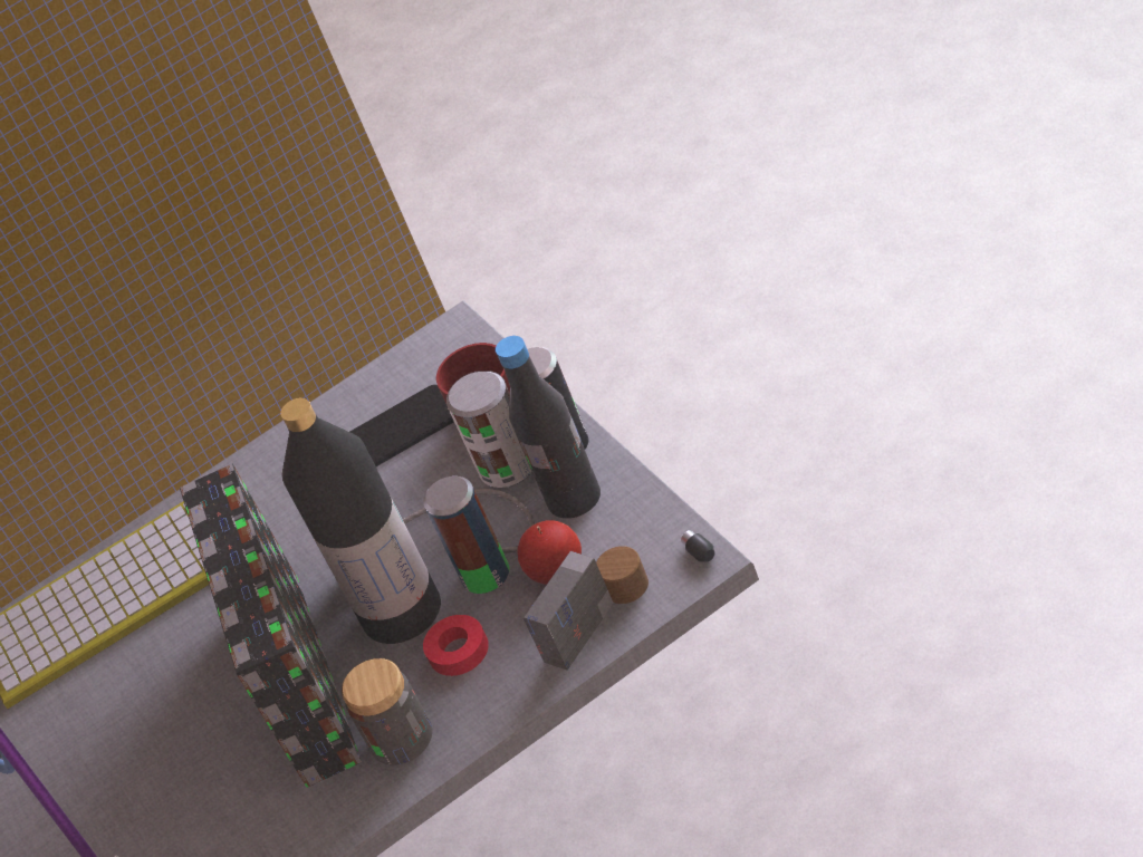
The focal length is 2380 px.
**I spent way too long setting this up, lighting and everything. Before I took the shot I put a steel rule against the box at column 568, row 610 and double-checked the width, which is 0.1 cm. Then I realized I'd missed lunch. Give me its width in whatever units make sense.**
I think there's been a mix-up: it looks like 0.1 m, not 0.1 cm.

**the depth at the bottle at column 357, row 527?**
Roughly 2.35 m.

